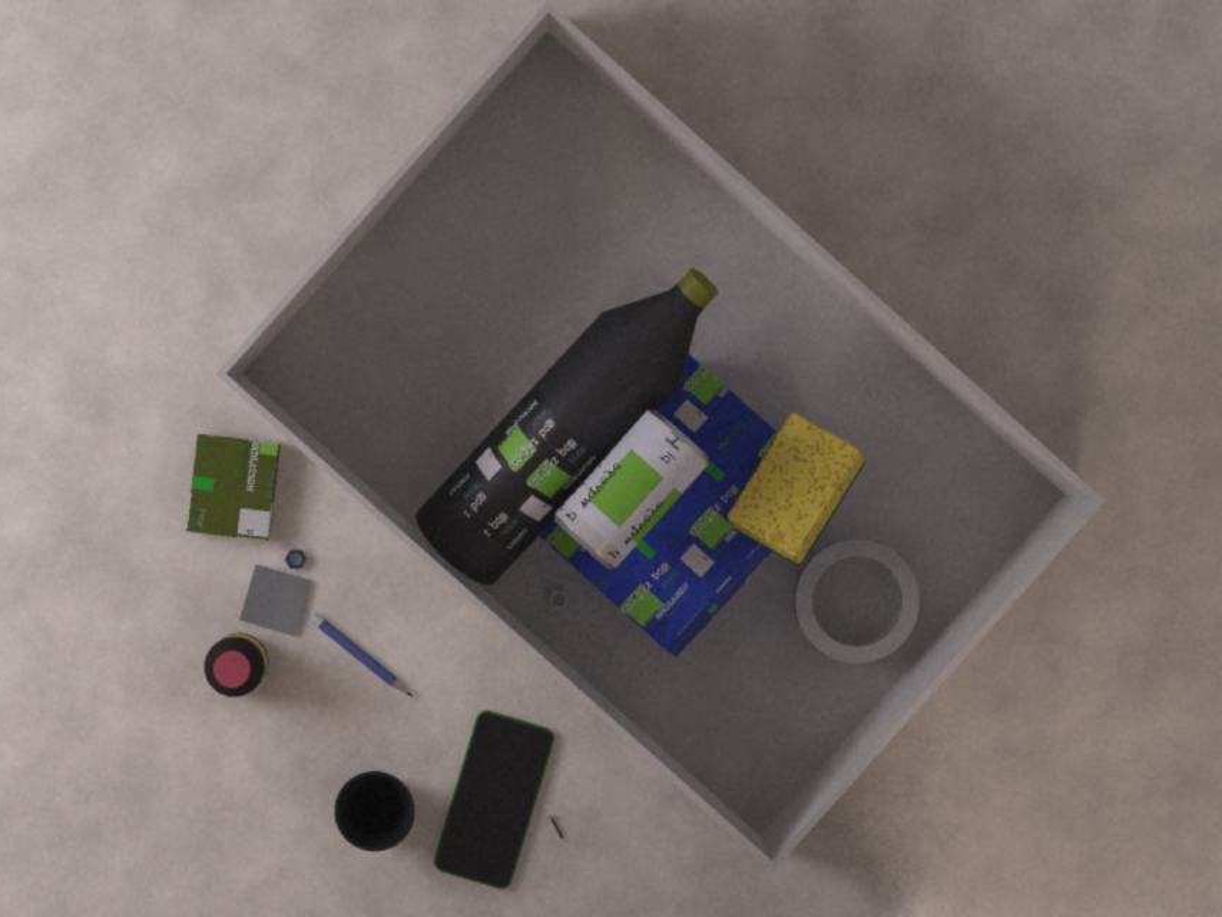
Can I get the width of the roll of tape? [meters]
0.11 meters.
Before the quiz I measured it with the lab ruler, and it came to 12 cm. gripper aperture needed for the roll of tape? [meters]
0.12 meters.
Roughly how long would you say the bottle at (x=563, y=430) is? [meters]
0.36 meters.
